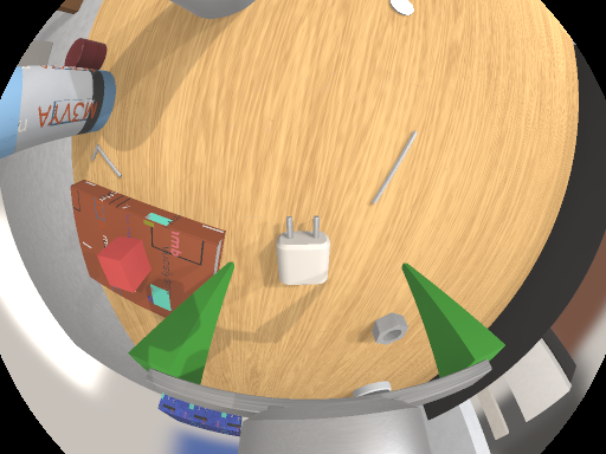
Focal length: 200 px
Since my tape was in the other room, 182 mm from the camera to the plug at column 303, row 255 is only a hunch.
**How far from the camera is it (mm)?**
about 142 mm

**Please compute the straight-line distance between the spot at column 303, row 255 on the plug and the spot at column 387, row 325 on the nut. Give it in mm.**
about 149 mm

